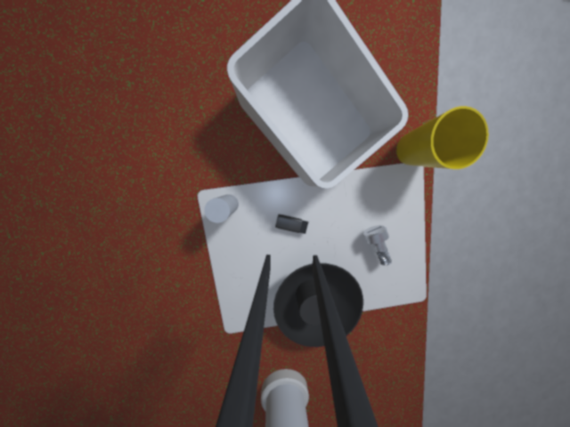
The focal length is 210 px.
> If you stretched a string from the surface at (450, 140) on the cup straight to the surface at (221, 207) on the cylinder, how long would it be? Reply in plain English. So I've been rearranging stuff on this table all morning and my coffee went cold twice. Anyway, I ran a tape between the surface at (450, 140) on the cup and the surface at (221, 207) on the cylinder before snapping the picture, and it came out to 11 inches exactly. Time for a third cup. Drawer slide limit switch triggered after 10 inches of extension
Straight line: 11 inches.
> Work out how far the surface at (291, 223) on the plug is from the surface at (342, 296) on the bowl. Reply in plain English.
It comes to 5.3 inches.
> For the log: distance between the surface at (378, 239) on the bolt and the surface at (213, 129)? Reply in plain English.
It comes to 10 inches.
